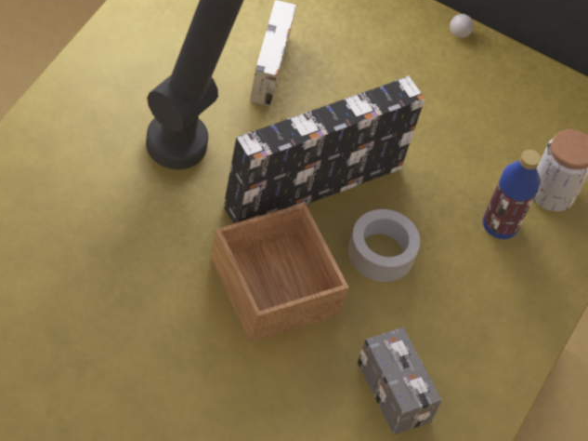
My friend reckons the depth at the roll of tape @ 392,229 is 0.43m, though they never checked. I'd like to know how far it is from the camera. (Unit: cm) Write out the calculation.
Actual size ≈ 11.0 cm
Edge pixels: (351, 234), (415, 256)
Apparent size = sqrt((415 - 351)^2 + (256 - 234)^2) = 68 px
Focal length ≈ 1560 px
Depth = focal length * actual size / apparent size = 1560 * 11.0 / 68 = 252.4 cm
